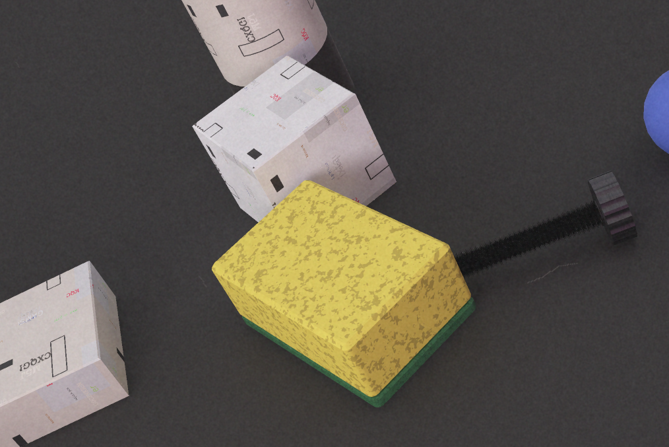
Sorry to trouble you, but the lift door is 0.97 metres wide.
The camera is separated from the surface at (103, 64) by 0.77 metres.
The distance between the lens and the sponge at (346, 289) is 0.47 metres.
